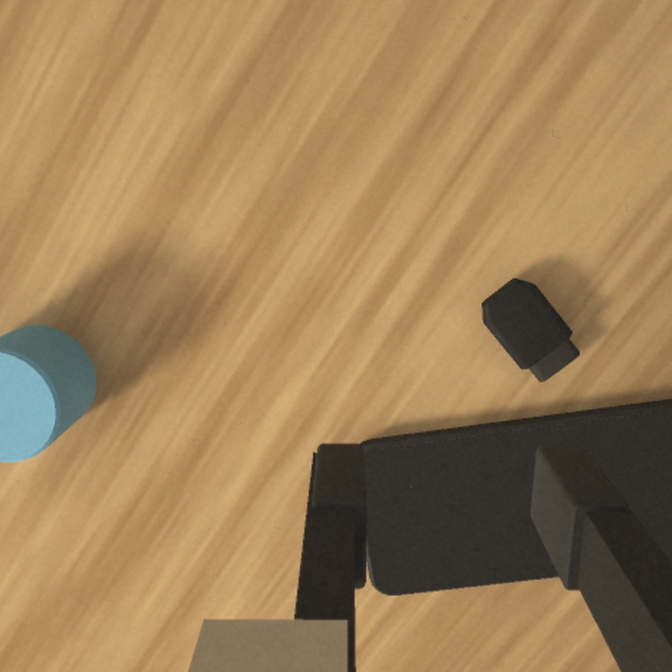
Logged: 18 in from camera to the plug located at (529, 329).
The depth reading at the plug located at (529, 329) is 18 in.
